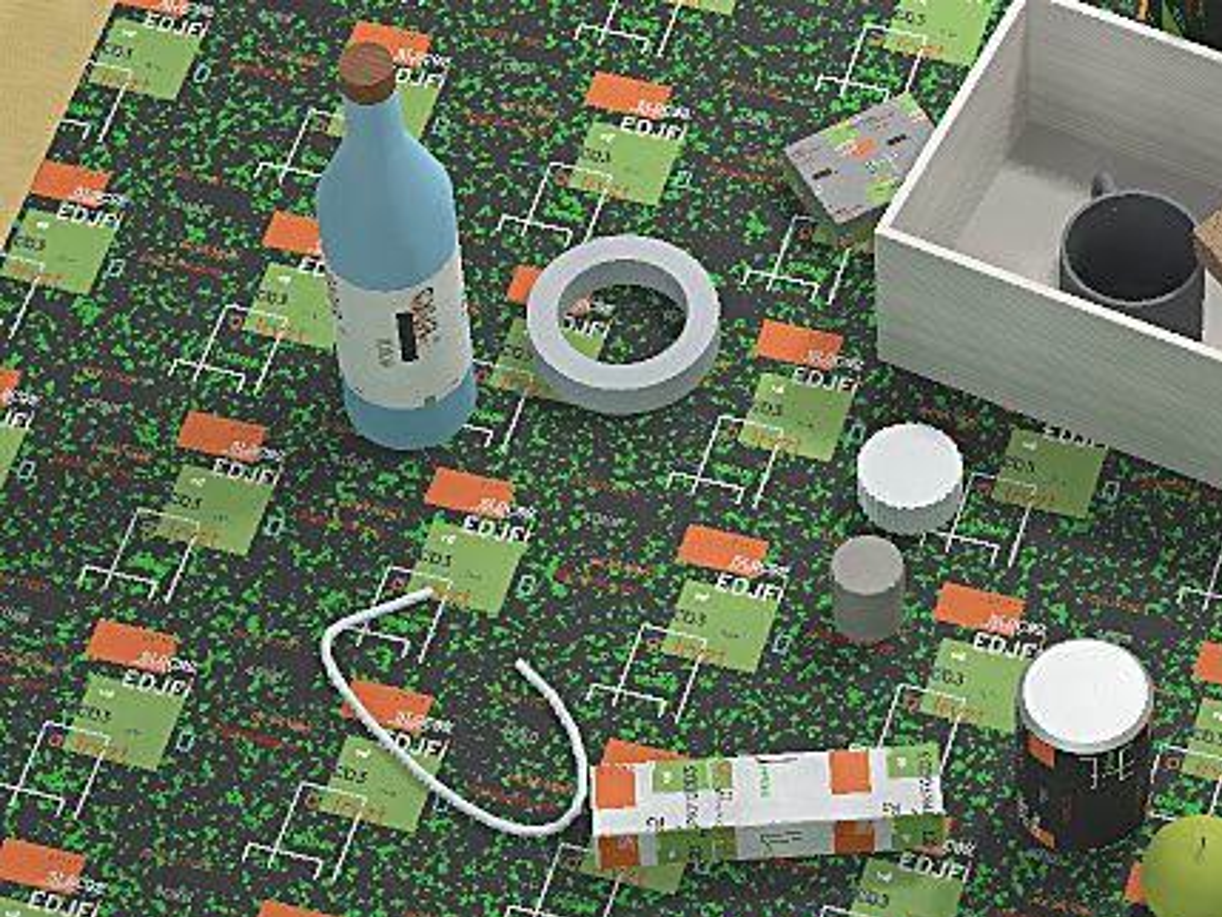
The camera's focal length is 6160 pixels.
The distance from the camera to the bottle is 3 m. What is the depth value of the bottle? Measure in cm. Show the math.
Depth ≈ 300.0 cm, as given
Answer: 300.0 cm
